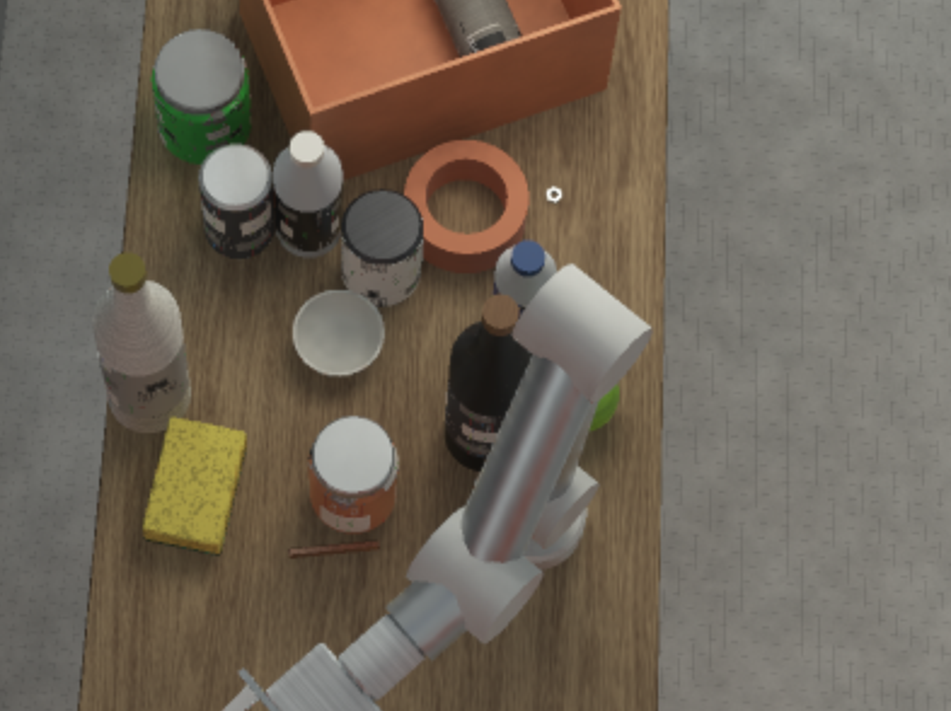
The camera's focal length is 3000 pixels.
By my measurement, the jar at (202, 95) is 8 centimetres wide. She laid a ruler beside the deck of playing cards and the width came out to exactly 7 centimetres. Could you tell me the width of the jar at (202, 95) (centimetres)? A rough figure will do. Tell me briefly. It's 8 centimetres, as stated.
